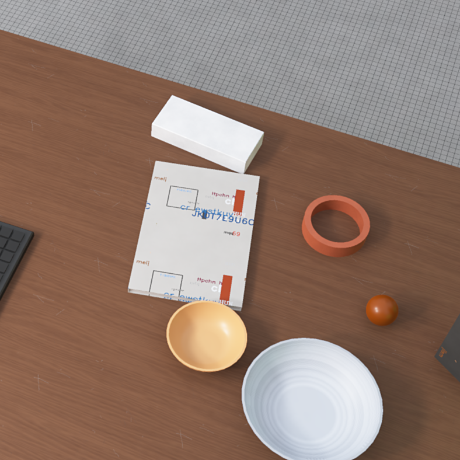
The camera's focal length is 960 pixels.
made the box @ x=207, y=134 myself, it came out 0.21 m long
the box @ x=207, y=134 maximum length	0.21 m
